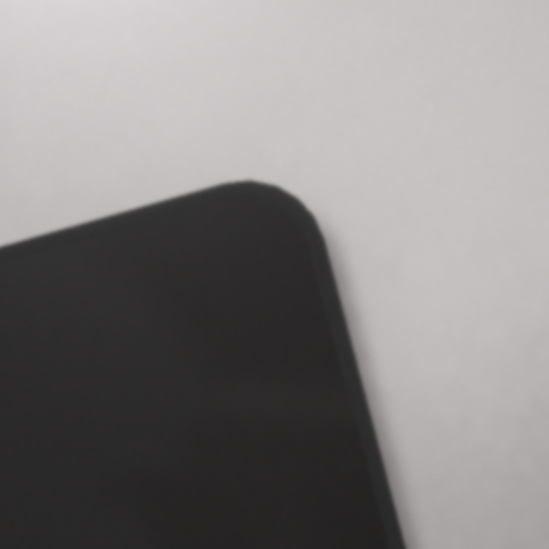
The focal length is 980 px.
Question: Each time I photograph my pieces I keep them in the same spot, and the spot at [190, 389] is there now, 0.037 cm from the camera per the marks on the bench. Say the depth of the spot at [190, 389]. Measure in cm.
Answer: I think there's been a mix-up: it looks like 11.7 cm, not 0.037 cm.

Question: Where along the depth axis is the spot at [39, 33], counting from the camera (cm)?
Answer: 12.2 cm, roughly.

